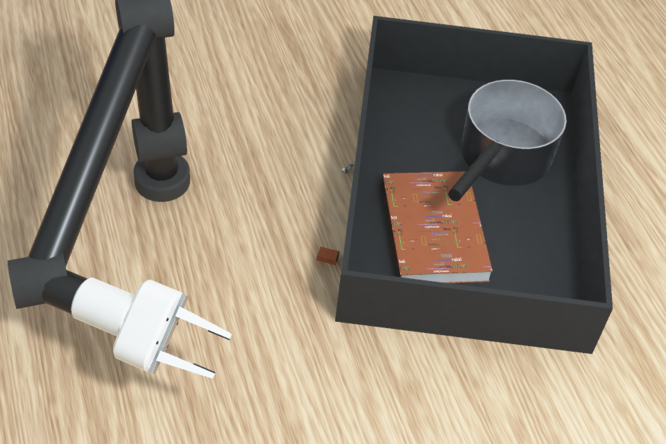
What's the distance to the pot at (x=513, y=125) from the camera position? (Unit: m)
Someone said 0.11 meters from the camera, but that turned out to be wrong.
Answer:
1.99 meters
